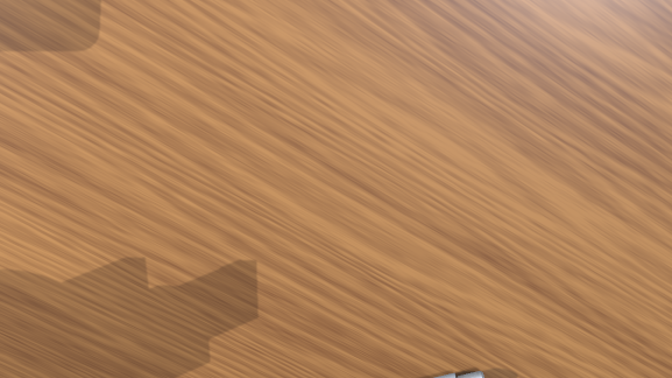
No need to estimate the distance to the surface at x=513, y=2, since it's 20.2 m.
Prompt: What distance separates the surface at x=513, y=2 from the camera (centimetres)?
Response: About 20.2 centimetres, going by the photo. Is 20.2 m a typo?

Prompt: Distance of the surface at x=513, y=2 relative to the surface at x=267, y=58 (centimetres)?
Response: approx 8 centimetres

